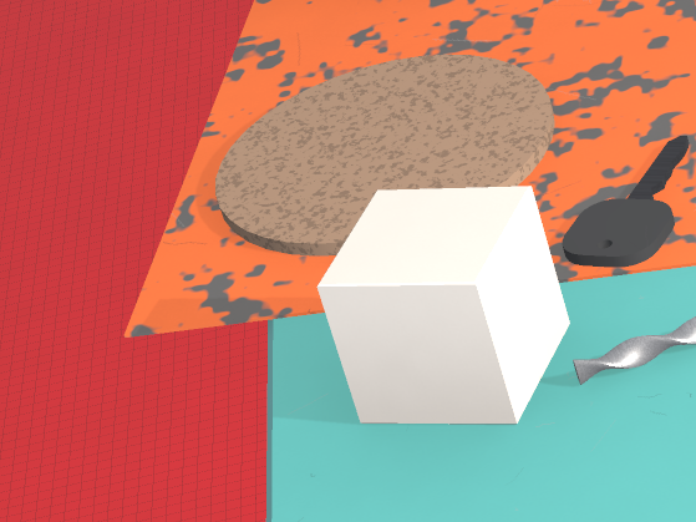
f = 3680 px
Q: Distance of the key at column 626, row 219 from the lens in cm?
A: I'd say 95.1 cm.
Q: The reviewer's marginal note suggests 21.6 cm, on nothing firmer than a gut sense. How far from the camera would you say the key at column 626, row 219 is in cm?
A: Somewhere near 95.1 cm.
